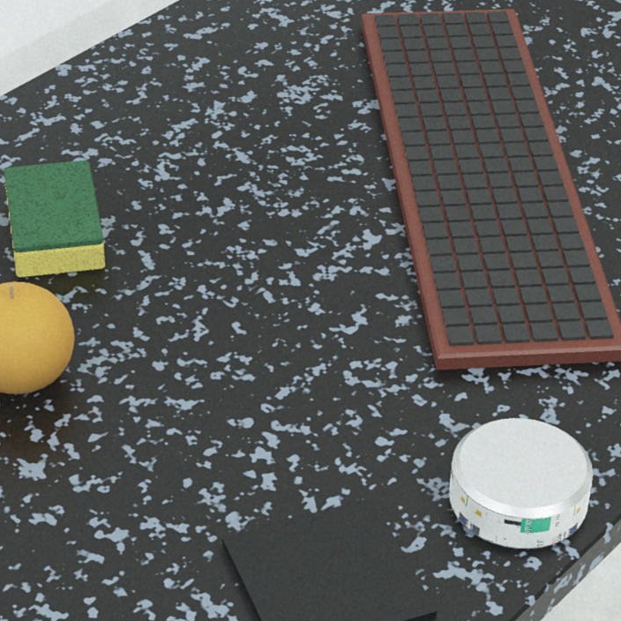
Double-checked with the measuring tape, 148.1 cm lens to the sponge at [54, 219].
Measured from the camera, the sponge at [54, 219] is 148.1 cm away.
